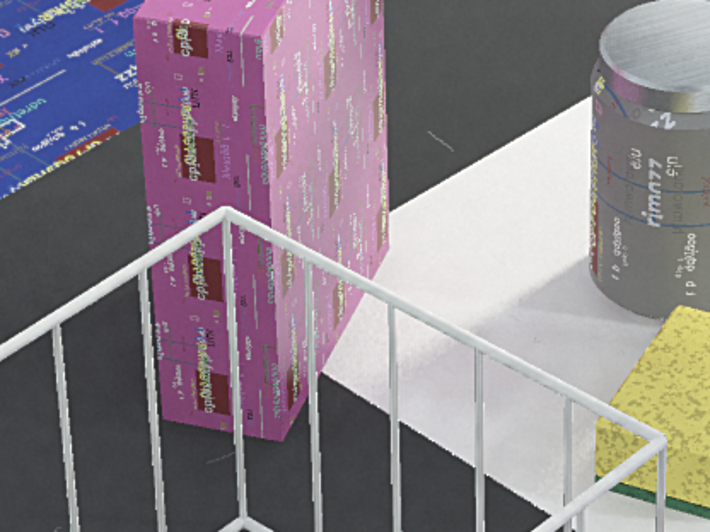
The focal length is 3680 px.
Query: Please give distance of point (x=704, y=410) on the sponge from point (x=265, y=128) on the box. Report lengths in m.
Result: 0.23 meters.
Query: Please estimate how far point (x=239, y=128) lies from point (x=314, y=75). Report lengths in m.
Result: 0.06 meters.
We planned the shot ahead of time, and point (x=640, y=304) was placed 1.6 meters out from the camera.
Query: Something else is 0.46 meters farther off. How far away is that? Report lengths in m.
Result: 2.06 meters.
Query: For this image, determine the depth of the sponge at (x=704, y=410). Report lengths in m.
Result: 1.5 meters.
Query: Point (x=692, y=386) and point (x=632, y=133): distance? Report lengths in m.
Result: 0.11 meters.
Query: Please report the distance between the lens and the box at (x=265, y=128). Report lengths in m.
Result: 1.45 meters.
